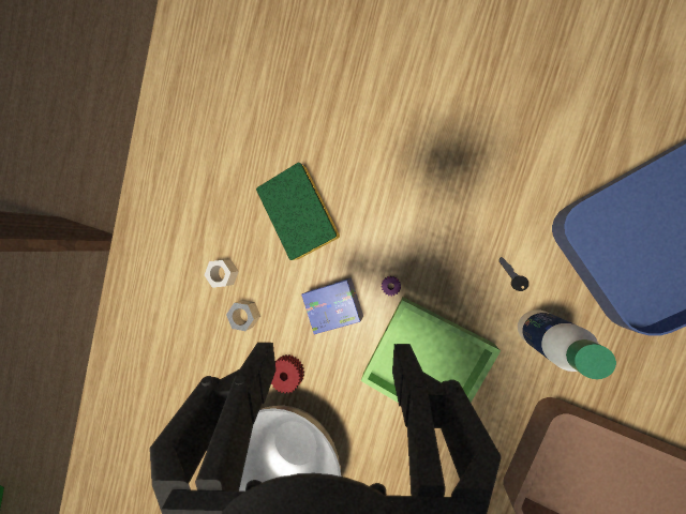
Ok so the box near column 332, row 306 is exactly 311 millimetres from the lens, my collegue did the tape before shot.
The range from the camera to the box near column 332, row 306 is 311 millimetres.
